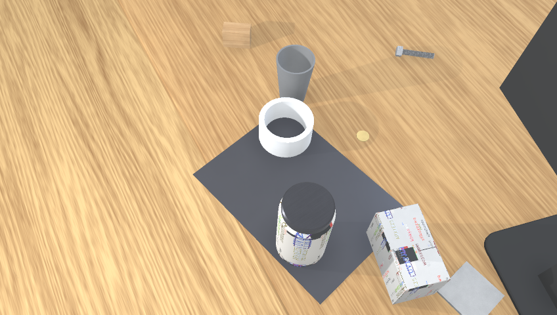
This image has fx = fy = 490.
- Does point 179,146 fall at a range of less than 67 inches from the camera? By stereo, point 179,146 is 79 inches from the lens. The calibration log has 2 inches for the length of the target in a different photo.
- No
